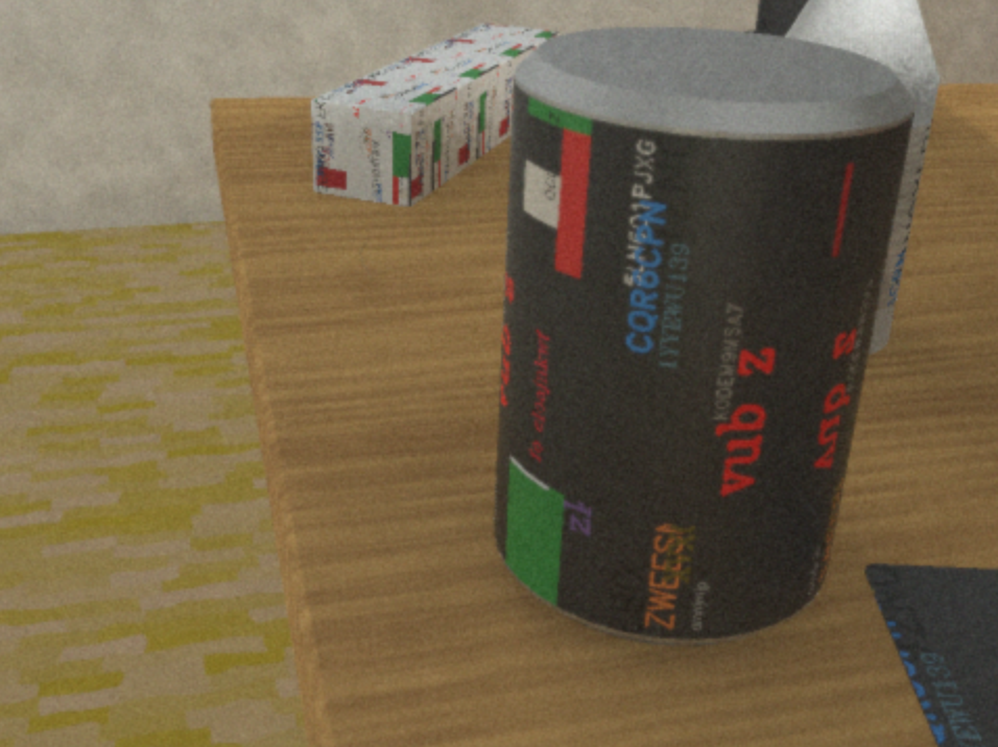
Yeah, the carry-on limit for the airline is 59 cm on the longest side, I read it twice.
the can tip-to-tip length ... 12 cm
